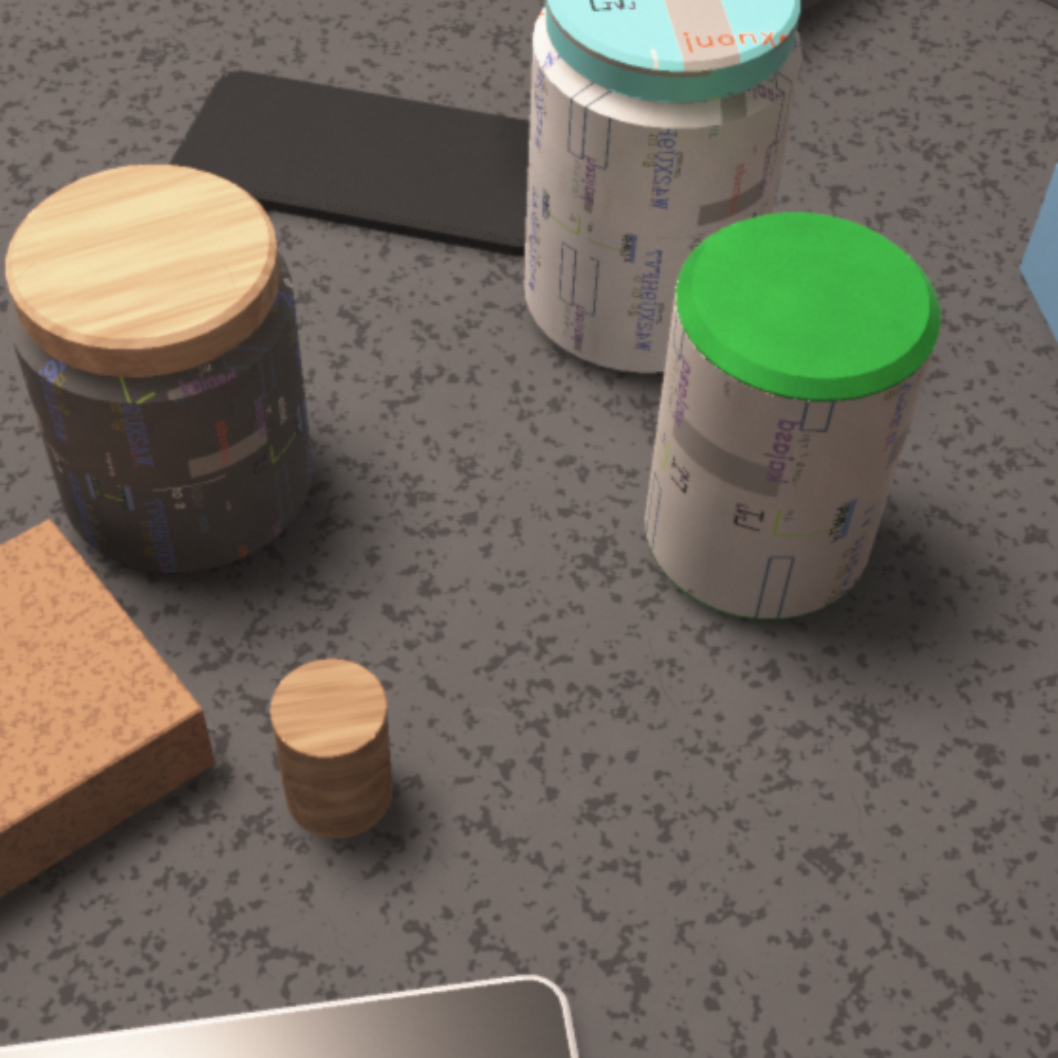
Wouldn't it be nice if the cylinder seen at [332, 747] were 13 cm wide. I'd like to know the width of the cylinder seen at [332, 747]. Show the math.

Distance from the camera ~ 45.3 cm
Edge pixels: (277, 752), (389, 744)
Apparent span = sqrt((389 - 277)**2 + (752 - 744)**2) = 112 px
Focal length ~ 1670 px
Actual span = distance from the camera * apparent span / focal length = 45.3 * 112 / 1670 = 3.0 cm
